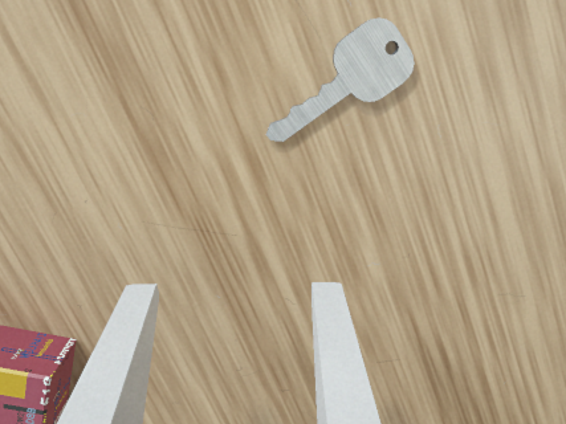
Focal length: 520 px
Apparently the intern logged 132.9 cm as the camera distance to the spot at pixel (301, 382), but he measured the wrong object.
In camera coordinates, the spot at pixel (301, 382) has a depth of 19 cm.
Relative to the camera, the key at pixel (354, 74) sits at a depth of 15.4 cm.
